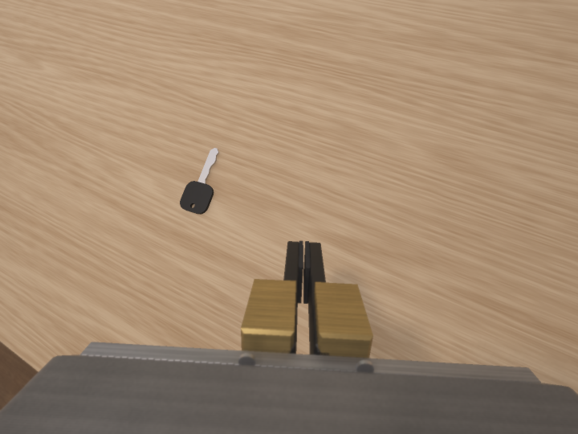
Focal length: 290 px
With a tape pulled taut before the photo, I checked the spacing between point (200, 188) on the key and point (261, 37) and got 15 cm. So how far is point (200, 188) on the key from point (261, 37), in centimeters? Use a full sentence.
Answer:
Point (200, 188) on the key and point (261, 37) are 15 cm apart.
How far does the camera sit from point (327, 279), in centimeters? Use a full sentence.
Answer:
The distance between the lens and point (327, 279) is 20 cm.
